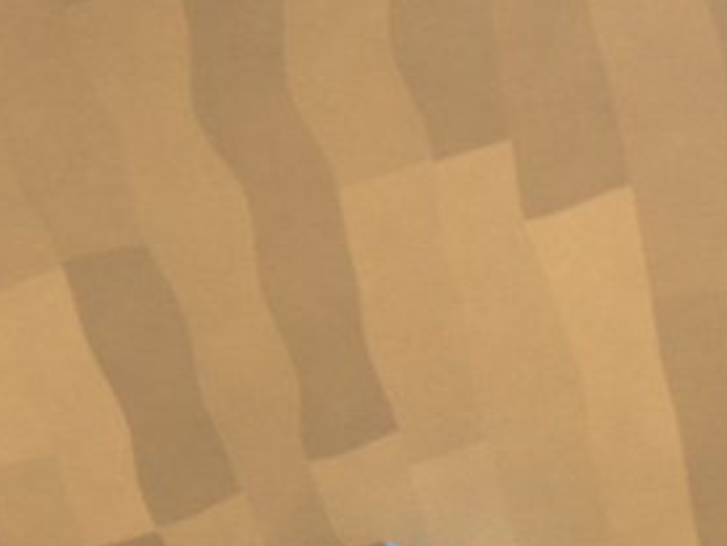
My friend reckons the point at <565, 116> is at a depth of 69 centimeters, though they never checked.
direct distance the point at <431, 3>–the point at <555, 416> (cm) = 8.8
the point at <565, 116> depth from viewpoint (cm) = 21.1
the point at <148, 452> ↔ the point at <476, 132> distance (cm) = 9.4
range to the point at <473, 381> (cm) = 22.7
